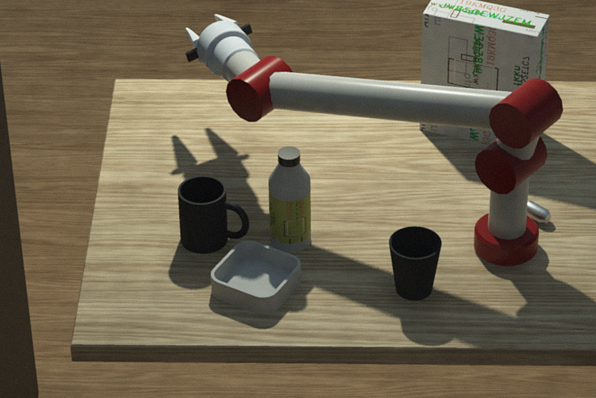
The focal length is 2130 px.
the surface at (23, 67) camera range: 4.45m
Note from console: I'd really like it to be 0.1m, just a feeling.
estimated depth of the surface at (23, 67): 4.45m
